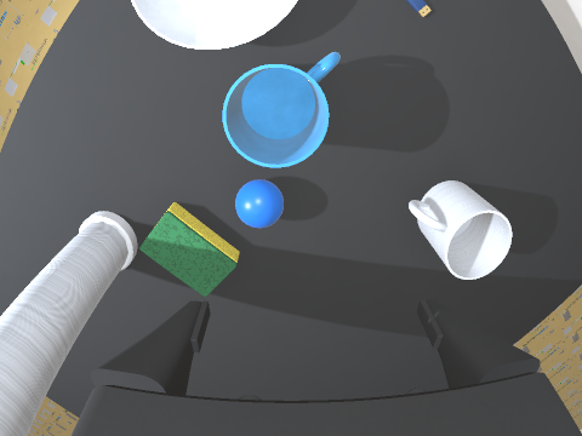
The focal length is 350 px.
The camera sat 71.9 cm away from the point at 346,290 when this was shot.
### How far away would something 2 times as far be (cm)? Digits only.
143.8

